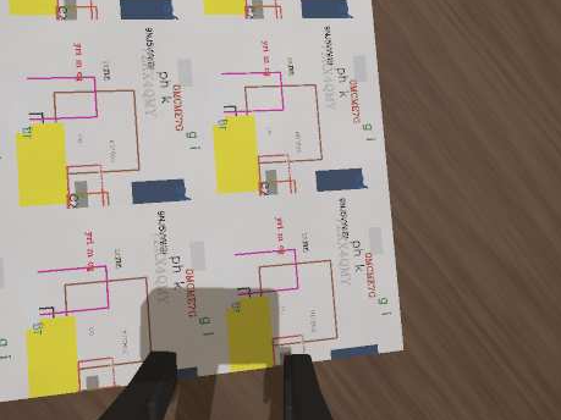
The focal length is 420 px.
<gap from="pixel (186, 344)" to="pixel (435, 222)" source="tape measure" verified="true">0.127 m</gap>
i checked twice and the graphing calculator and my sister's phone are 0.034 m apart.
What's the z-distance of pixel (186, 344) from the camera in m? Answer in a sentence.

The camera sees pixel (186, 344) at a depth of 0.177 m.

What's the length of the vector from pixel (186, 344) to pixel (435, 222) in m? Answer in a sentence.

As the crow flies, pixel (186, 344) to pixel (435, 222) is 0.127 m.

